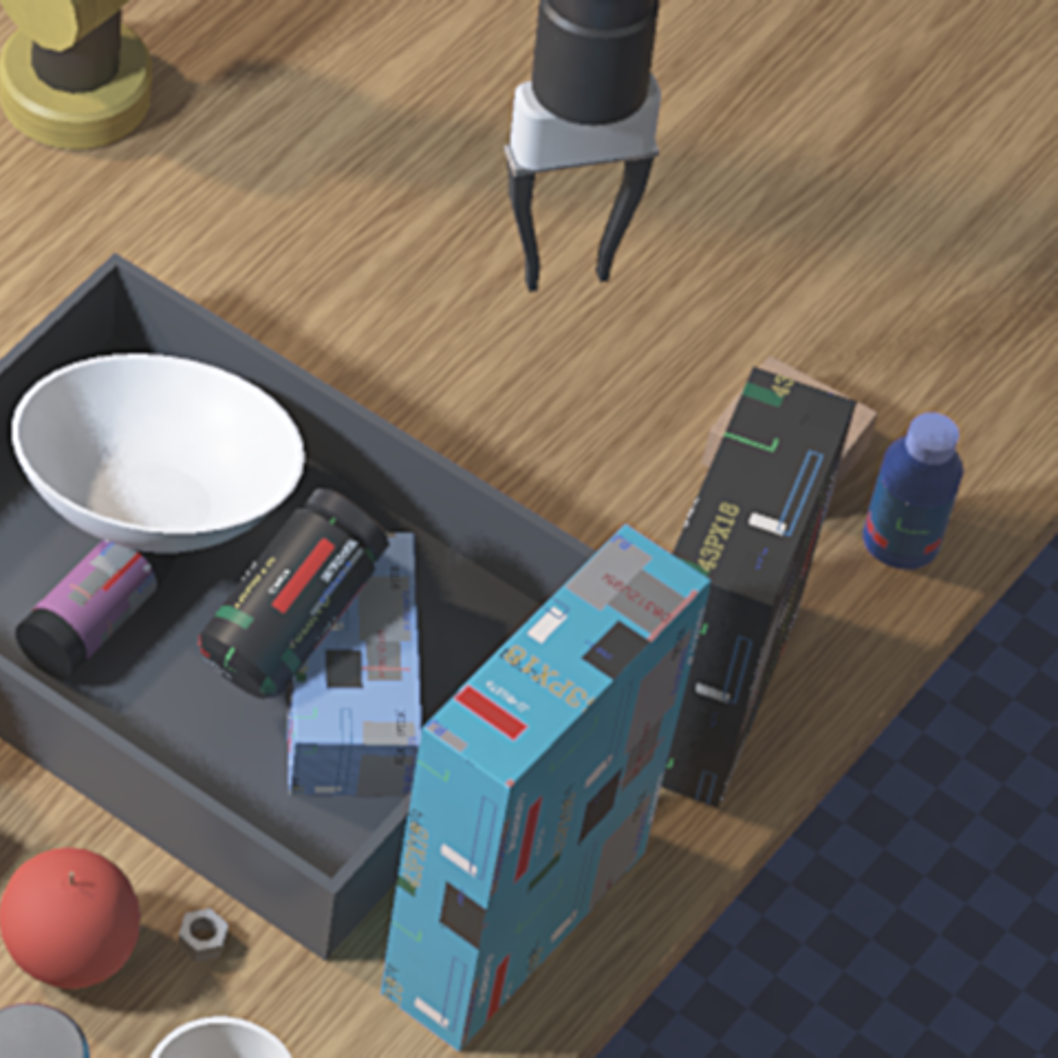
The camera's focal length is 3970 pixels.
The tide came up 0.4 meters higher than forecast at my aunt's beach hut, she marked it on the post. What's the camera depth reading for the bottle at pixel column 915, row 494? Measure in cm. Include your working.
True span ≈ 4.9 cm
Endpoints: (877, 478), (953, 502)
Span in pixels = sqrt((953 - 877)^2 + (502 - 478)^2) = 80 px
Distance = focal length * true span / span in pixels = 3970 * 4.9 / 80 = 243.2 cm
